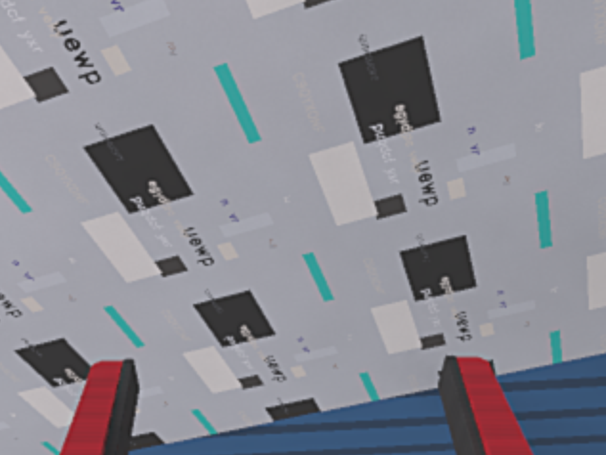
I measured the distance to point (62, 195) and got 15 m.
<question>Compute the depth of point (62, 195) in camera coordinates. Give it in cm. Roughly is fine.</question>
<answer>That 15 m doesn't fit this picture. I'd estimate 15 cm.</answer>
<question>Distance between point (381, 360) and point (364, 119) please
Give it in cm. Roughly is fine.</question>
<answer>9 cm</answer>
